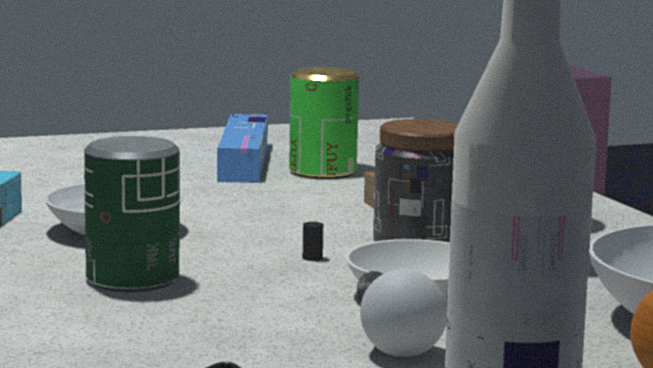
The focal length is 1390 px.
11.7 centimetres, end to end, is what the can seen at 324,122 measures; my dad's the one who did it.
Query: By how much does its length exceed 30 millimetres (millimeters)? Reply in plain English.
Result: That would be 87 millimetres.
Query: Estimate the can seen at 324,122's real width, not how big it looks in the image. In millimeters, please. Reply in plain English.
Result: Measured across, the can seen at 324,122 comes to 72 millimetres.
